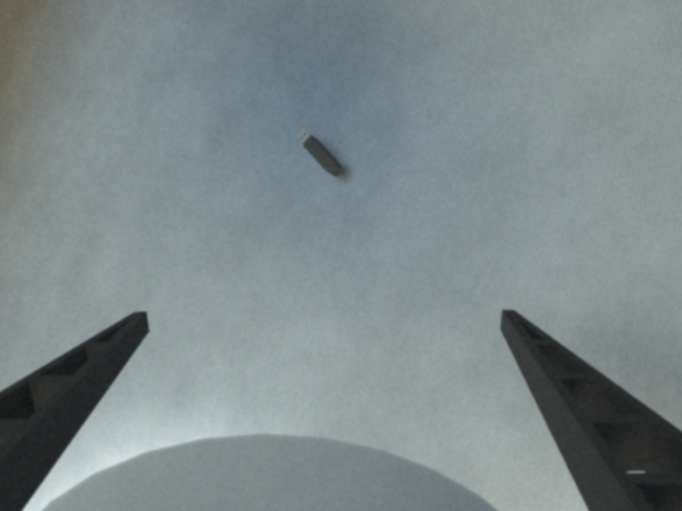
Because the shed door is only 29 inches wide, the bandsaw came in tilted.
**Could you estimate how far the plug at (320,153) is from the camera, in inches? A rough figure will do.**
16 inches

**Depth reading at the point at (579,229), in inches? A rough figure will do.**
12 inches

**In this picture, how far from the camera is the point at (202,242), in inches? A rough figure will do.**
18 inches

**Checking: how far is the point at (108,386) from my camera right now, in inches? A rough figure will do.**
5 inches

